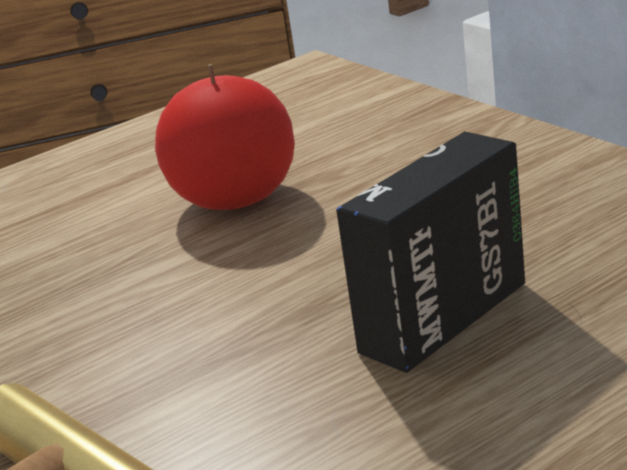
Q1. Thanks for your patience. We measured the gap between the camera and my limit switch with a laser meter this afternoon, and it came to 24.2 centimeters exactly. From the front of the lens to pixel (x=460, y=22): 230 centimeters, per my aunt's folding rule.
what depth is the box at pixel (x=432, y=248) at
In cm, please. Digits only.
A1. 36.8

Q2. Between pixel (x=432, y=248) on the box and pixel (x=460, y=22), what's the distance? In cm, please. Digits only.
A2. 199.1

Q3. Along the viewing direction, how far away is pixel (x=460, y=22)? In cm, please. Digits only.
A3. 230

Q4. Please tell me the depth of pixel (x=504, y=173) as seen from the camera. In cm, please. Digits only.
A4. 38.7

